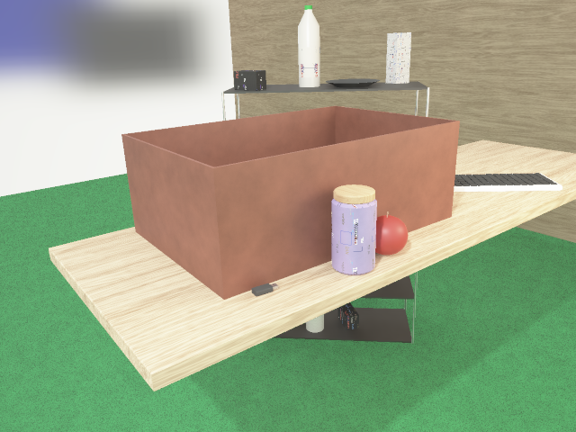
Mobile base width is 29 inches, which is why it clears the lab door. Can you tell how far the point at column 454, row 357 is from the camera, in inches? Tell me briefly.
83.1 inches.

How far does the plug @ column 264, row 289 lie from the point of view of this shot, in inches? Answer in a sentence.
I'd estimate 31.8 inches.

